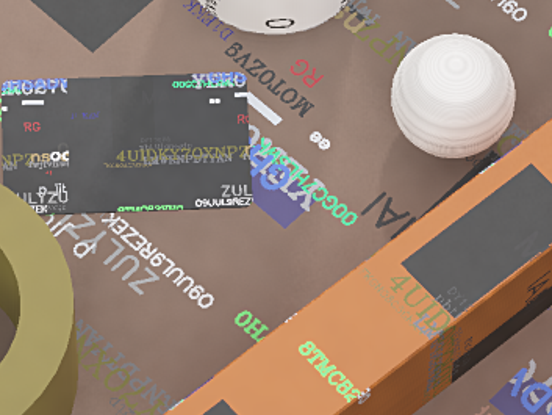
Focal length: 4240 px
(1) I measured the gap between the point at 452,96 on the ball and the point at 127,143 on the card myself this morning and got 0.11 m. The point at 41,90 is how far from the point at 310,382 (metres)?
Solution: 0.16 m
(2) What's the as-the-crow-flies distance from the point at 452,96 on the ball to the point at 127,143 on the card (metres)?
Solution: I'll go with the given 0.11 m.
